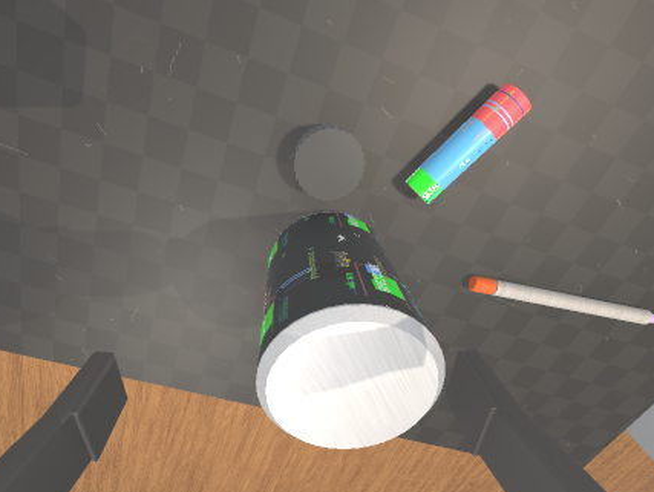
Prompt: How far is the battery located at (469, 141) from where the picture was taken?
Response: 7.9 inches

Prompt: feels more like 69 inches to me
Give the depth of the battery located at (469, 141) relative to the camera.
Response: 7.9 inches

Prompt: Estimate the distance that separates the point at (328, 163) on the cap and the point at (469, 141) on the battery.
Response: 2.8 inches

